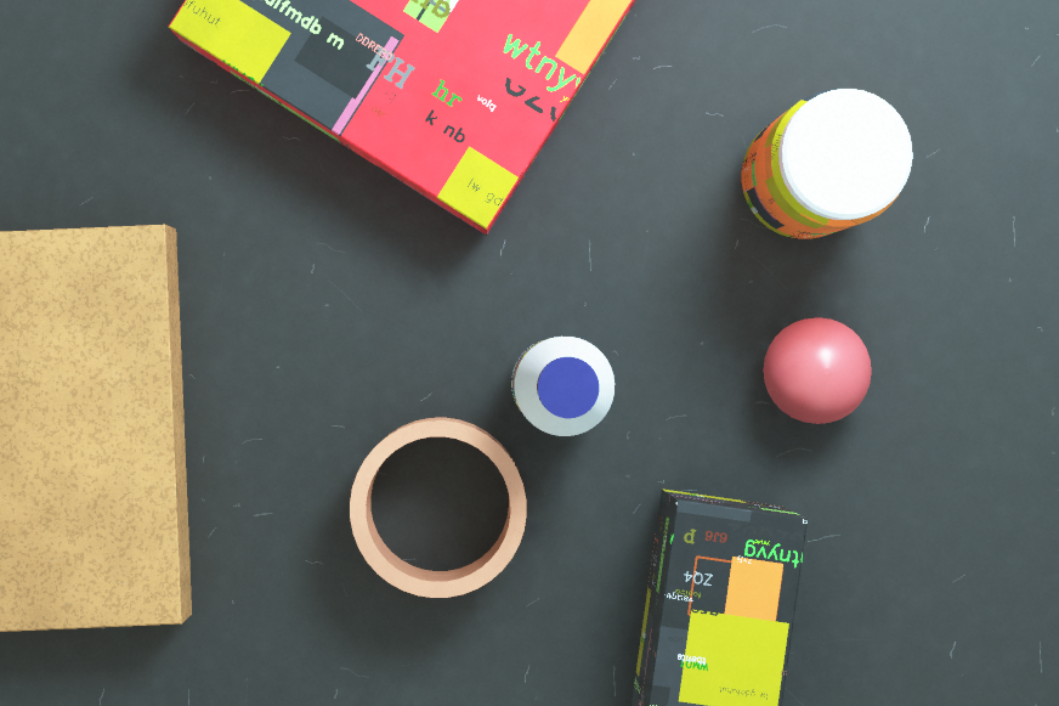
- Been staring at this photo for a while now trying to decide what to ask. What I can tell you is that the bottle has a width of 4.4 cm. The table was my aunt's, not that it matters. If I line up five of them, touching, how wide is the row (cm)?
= 22
